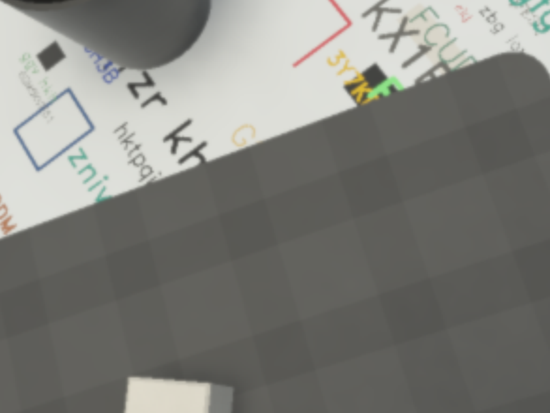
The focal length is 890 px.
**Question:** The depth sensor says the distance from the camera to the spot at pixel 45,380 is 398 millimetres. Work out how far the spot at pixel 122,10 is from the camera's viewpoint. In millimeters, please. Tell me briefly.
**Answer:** 351 millimetres from the camera.

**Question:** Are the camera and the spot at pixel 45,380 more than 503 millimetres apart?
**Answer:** nope

